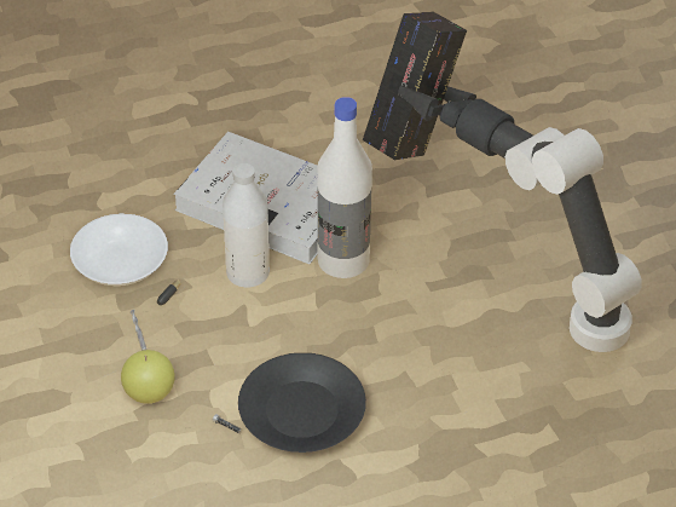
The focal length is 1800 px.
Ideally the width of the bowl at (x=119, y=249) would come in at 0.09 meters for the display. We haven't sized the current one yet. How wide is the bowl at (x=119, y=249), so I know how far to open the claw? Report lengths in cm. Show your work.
Depth ≈ 261.7 cm
Endpoints: (70, 249), (166, 249)
Size in the image = 166 − 70 = 96 px
Physical size = depth × size in the image / focal length = 261.7 × 96 / 1800 = 14.0 cm
